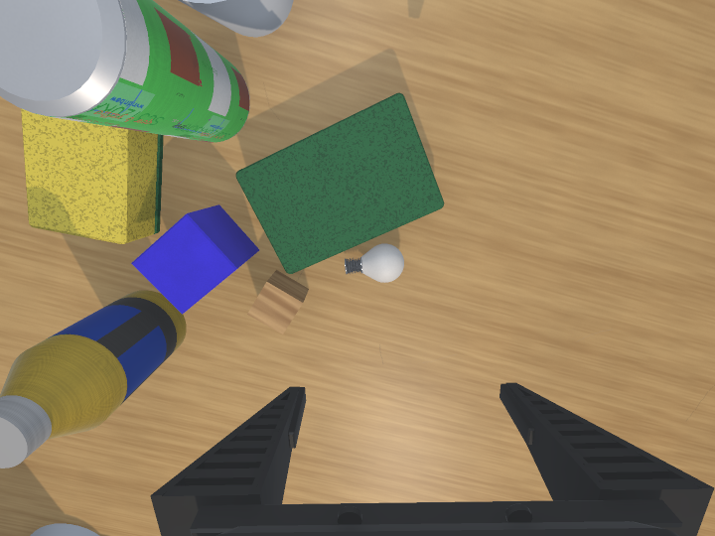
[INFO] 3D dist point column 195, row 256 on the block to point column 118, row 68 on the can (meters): 0.12
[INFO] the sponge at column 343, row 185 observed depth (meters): 0.22
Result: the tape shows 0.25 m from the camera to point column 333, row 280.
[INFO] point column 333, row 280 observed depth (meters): 0.25
